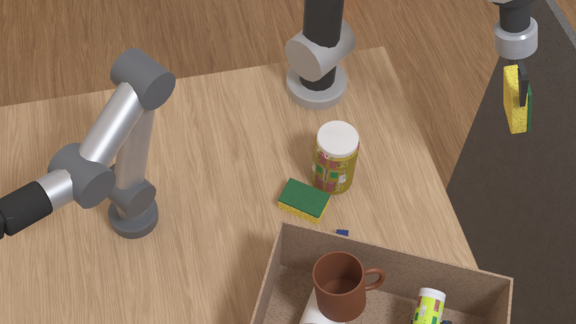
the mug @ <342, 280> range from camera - 133 cm
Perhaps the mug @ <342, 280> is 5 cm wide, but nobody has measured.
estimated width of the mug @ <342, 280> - 10 cm
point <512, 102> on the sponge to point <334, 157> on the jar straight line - 35 cm
